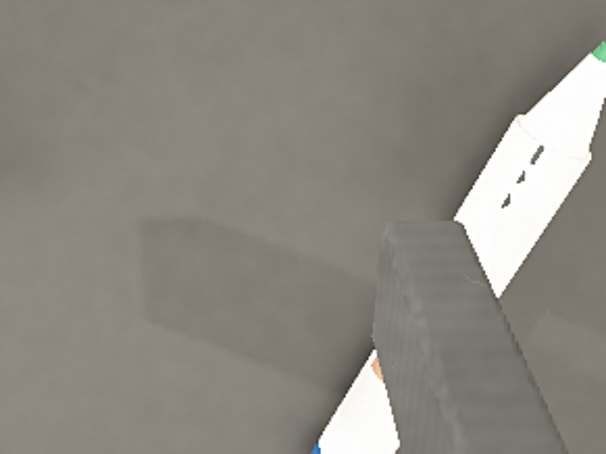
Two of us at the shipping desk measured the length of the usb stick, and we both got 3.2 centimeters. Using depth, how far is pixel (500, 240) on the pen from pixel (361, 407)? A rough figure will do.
approximately 4 centimeters
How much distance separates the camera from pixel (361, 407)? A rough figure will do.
approximately 15 centimeters
